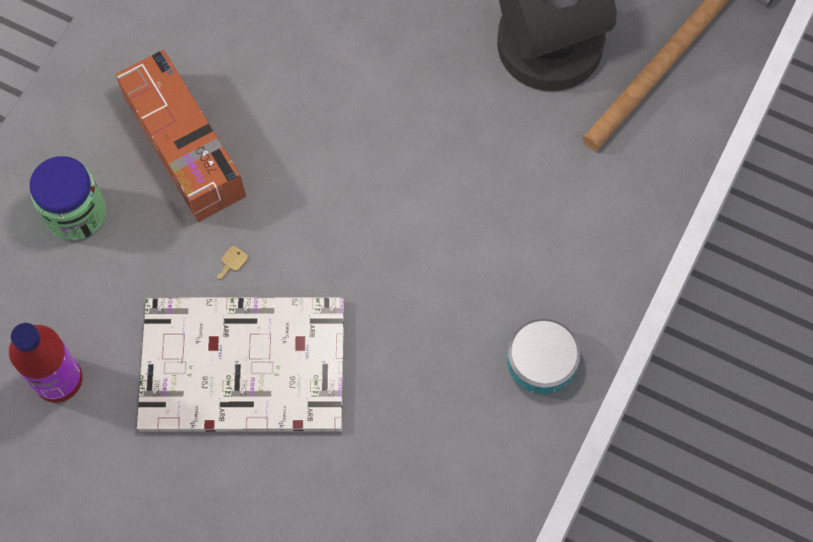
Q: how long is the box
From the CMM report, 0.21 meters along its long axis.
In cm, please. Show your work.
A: True span ~ 21.0 cm (as stated)
There's nothing to calculate: the length is 21.0 cm.
